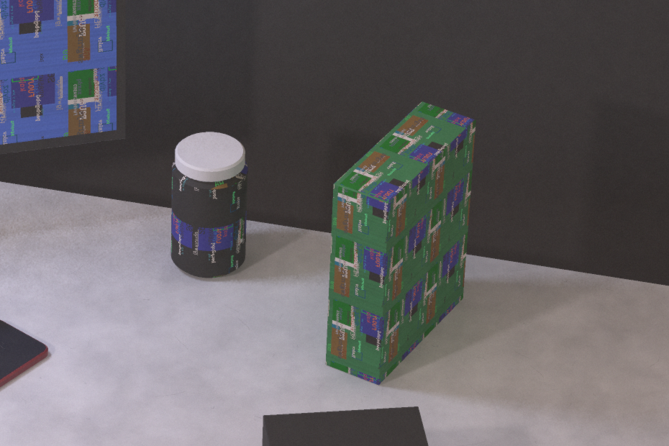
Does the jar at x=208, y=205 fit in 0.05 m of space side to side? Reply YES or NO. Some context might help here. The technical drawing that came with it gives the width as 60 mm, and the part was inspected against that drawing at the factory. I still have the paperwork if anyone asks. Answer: NO
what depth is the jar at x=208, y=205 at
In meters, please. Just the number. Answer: 2.8
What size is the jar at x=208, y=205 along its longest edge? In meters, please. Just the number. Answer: 0.12
